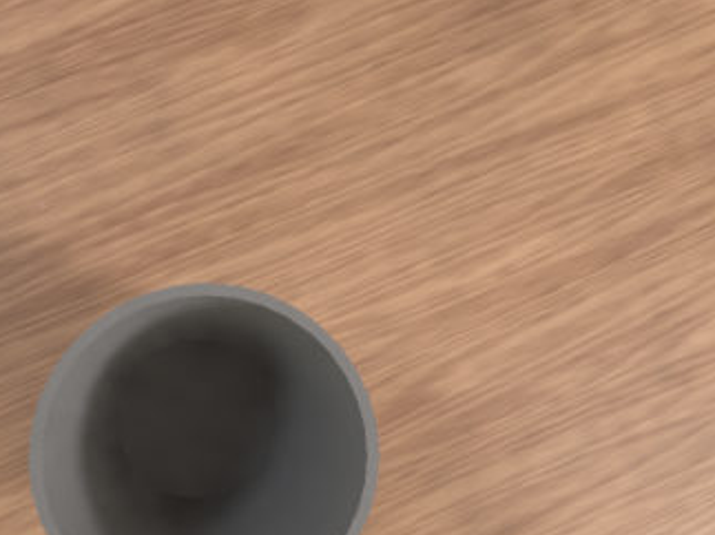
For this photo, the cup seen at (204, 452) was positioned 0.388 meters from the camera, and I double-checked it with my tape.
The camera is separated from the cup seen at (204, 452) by 0.388 meters.
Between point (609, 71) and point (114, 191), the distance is 0.237 meters.
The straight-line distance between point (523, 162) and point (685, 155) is 0.078 meters.
